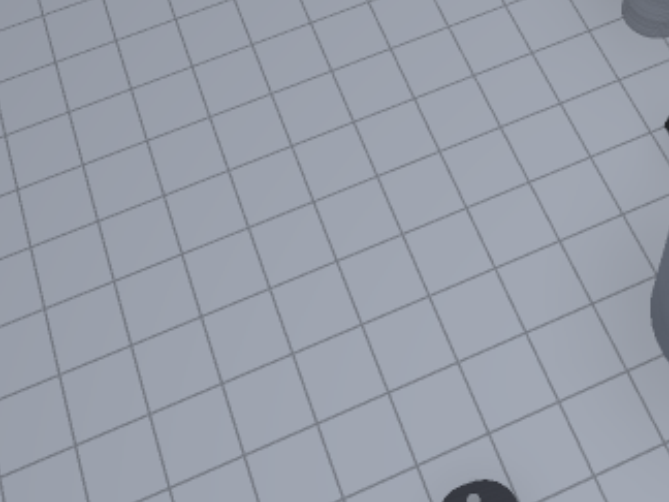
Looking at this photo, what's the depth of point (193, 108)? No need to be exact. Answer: about 30 cm
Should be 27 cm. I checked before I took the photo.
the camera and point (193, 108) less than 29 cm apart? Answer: yes
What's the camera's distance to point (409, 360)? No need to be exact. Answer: about 23 cm
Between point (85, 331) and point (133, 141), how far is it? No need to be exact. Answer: about 6 cm
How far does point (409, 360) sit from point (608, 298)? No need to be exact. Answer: about 6 cm
